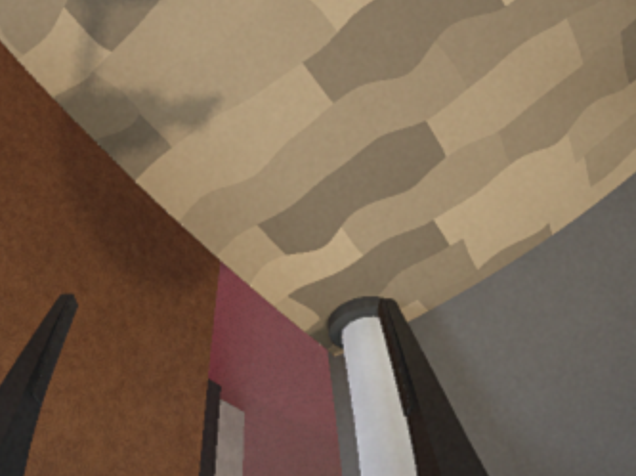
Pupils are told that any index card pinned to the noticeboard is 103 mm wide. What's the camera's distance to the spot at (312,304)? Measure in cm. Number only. 50.4
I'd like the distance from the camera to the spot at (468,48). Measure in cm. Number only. 32.4
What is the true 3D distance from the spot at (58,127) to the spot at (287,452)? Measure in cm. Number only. 230
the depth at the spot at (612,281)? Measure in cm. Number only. 39.7
